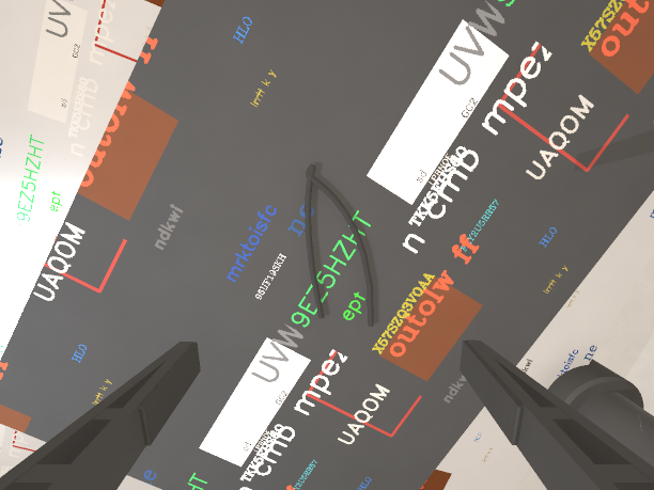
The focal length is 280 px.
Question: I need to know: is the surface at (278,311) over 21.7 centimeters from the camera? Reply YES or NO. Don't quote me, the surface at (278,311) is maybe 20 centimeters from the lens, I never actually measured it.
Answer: YES

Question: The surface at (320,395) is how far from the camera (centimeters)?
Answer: About 28.2 centimeters

